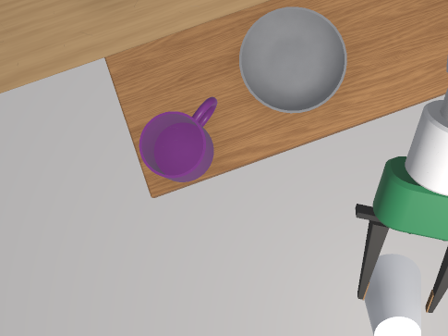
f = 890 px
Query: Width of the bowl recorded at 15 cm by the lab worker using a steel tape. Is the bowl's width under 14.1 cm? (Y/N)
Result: N
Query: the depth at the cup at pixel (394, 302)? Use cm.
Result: 98.4 cm from the camera.
